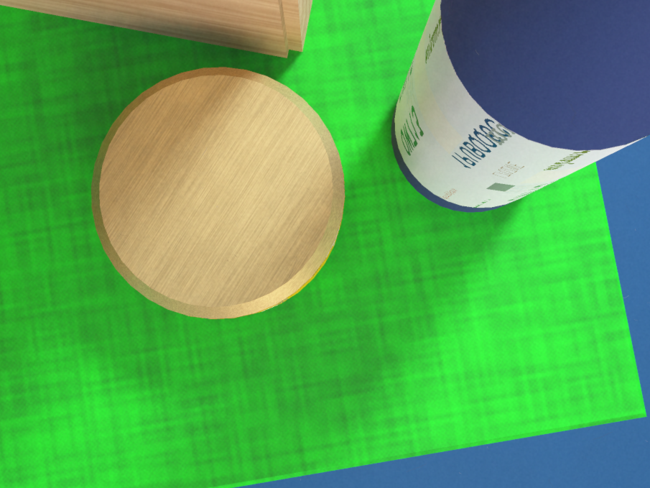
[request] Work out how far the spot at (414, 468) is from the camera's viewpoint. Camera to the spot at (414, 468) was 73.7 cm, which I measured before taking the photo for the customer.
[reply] The camera is 73.7 cm from the spot at (414, 468).
